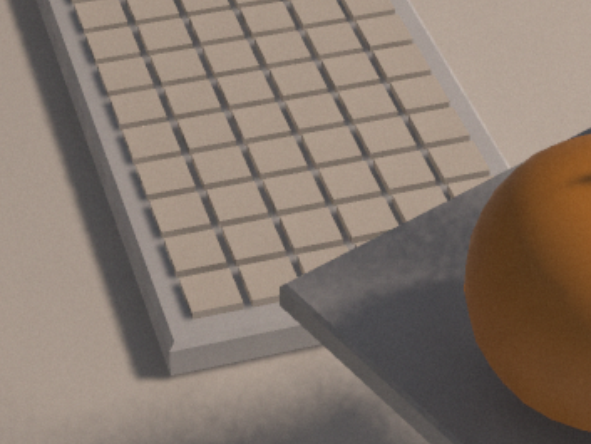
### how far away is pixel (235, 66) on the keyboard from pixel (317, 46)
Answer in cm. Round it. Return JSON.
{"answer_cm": 3}

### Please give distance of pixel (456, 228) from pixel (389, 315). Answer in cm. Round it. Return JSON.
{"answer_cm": 3}

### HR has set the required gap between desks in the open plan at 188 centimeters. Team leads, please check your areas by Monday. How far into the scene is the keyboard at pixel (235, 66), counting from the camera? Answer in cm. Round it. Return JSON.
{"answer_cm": 70}

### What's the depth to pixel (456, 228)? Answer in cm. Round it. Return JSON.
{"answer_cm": 47}

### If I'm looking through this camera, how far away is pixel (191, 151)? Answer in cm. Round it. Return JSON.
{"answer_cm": 67}

